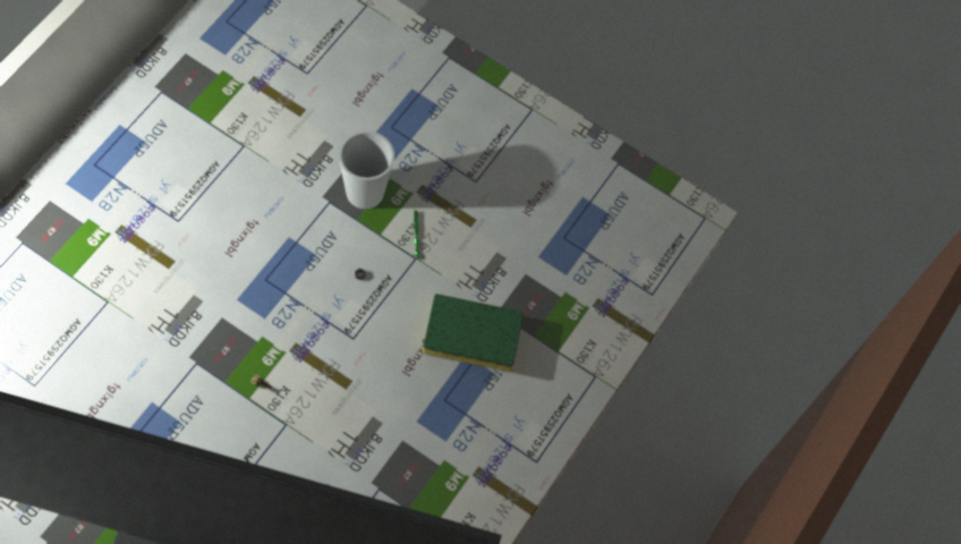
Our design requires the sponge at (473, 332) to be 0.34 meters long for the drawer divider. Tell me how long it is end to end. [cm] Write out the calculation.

Distance from the camera ≈ 188.2 cm
Endpoints: (429, 323), (517, 341)
Size in the image = √((517 - 429)² + (341 - 323)²) = 90 px
Focal length ≈ 1540 px
Actual size = distance from the camera · size in the image / focal length = 188.2 · 90 / 1540 = 11.0 cm
